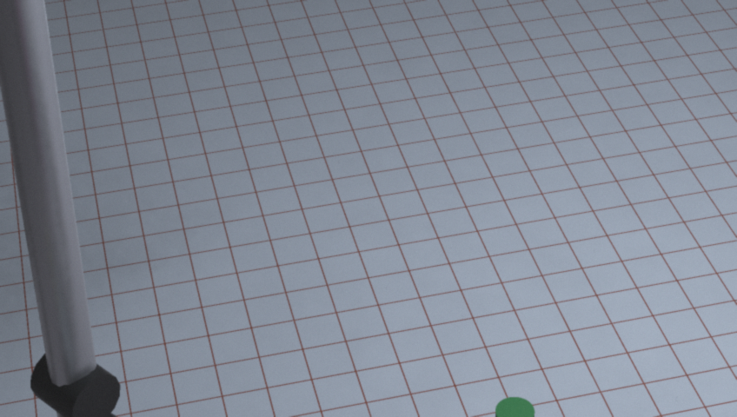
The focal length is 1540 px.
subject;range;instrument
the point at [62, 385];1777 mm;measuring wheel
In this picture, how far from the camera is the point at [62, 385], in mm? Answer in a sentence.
The range from the camera to the point at [62, 385] is 1777 mm.
